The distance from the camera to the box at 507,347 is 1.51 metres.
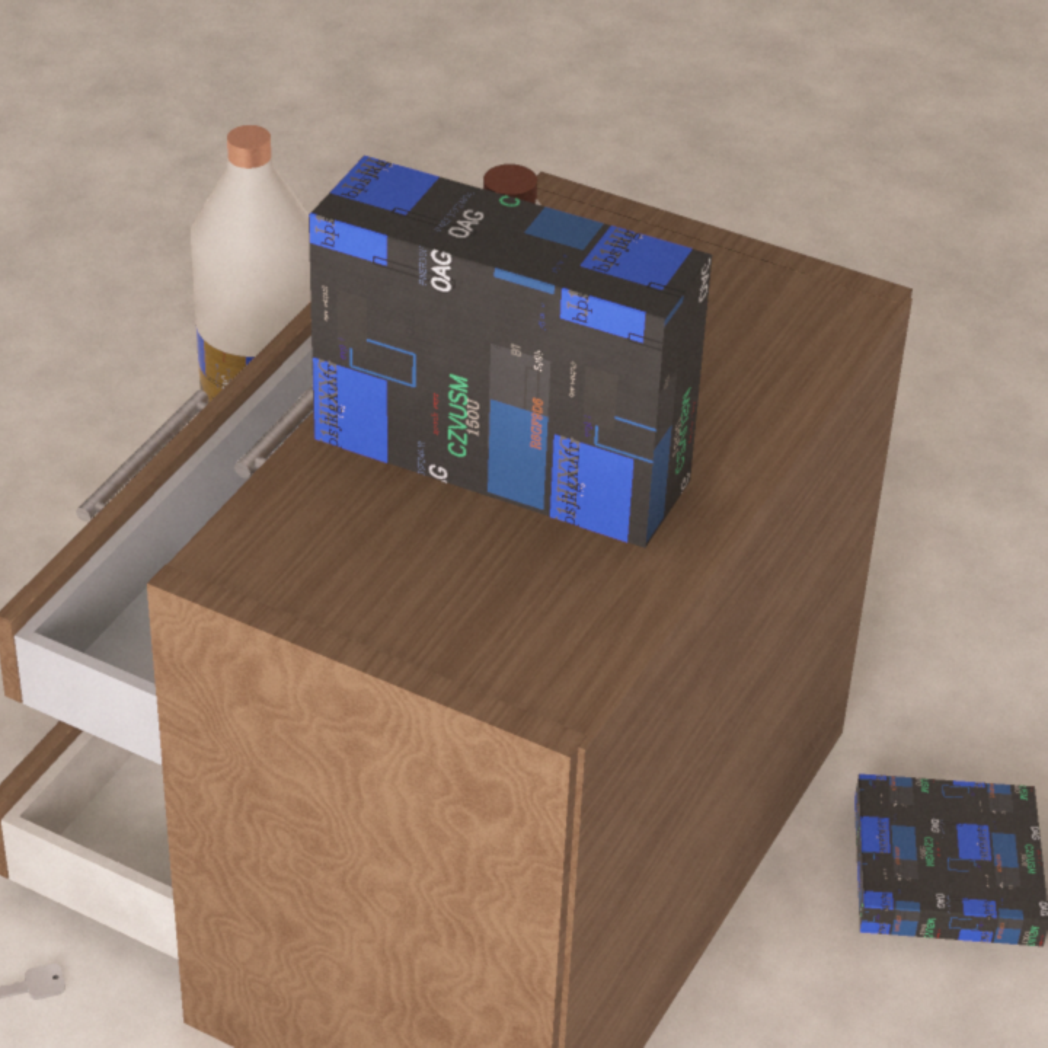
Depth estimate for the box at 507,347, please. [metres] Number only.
1.51
